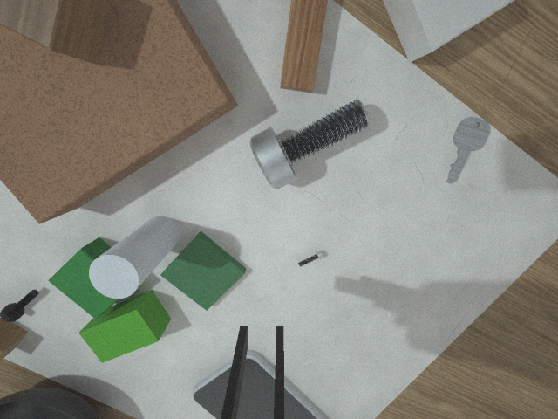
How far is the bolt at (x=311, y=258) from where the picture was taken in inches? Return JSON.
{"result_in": 8.8}
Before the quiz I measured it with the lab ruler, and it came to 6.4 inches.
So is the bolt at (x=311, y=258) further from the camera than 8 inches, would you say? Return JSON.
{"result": false}
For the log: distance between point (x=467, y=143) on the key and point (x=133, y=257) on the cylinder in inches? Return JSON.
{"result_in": 6.6}
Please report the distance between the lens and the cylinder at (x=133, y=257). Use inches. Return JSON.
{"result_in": 4.6}
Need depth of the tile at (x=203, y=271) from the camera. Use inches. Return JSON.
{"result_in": 6.4}
